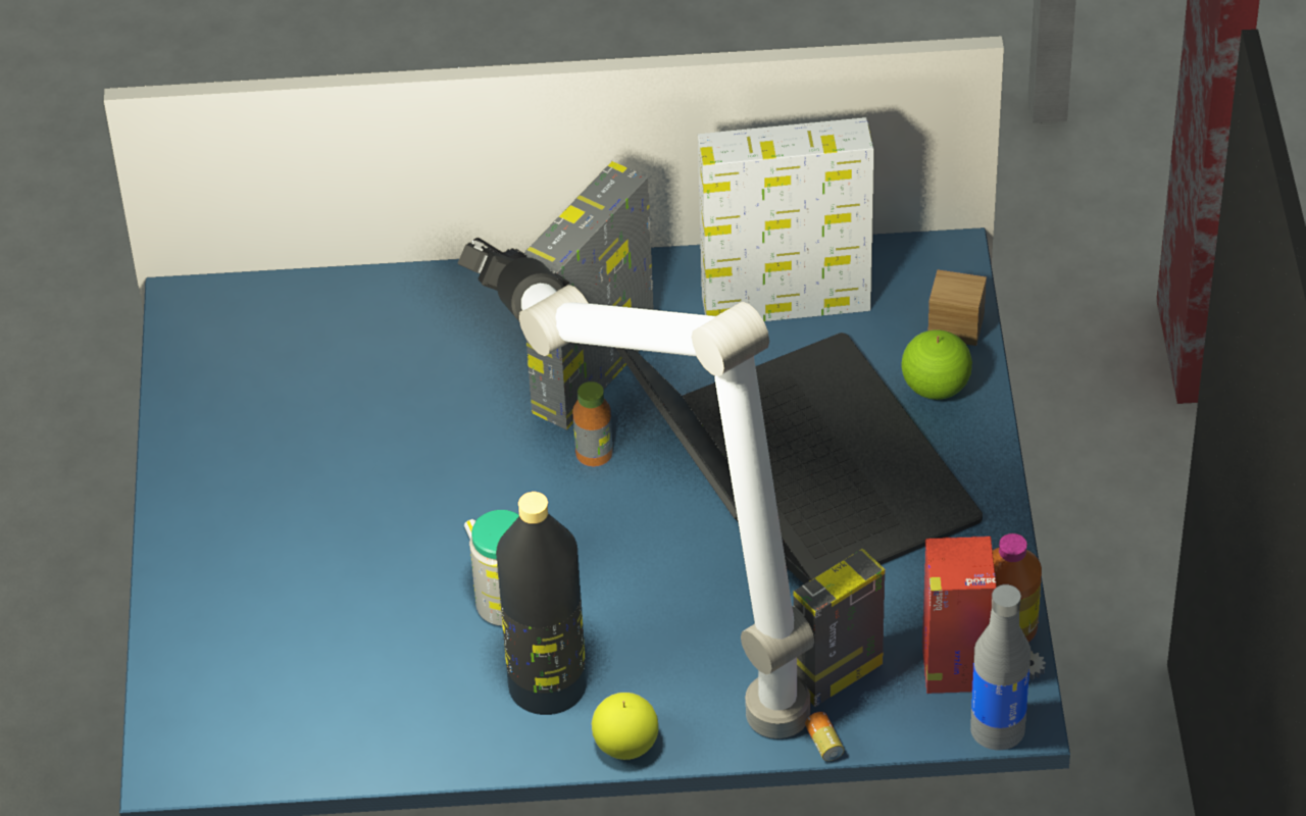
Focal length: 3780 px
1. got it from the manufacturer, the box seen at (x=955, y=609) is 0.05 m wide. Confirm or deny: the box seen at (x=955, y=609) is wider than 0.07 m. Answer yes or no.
no
